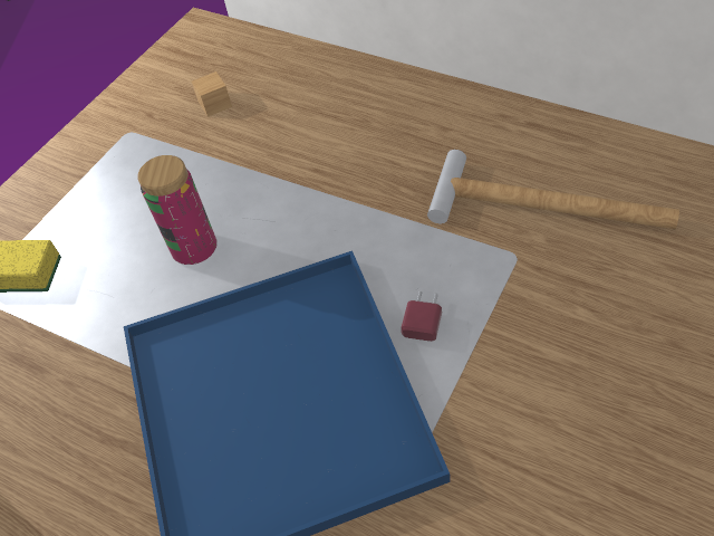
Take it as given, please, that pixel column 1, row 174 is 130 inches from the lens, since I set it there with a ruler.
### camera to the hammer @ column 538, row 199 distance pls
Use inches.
51.3 inches

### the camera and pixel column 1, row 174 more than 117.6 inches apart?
yes

